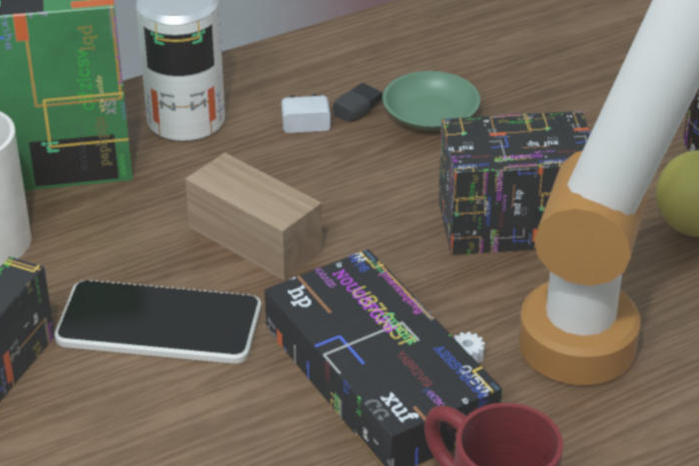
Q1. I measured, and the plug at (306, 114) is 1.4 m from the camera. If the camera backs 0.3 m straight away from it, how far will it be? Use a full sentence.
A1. It works out to 1.7 m.

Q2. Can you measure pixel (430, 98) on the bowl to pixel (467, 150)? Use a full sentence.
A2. A string stretched from pixel (430, 98) on the bowl to pixel (467, 150) would measure 0.2 m.

